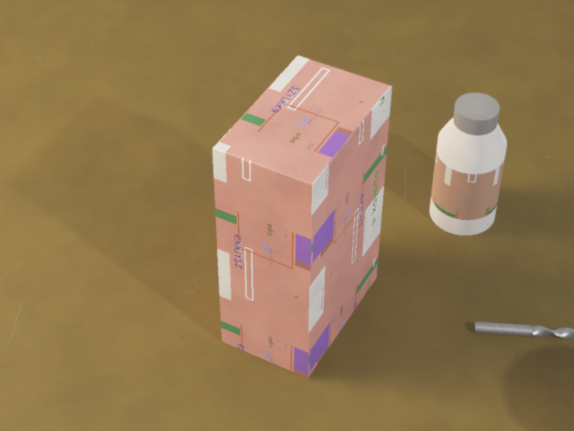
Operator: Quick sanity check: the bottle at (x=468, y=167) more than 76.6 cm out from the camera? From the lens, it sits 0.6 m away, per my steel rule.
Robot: No.
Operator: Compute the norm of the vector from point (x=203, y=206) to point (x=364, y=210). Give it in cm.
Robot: Approx. 12.4 cm.
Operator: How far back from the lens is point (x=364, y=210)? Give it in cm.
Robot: Approx. 55.2 cm.
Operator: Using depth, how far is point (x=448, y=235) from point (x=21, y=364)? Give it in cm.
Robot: Approx. 22.6 cm.
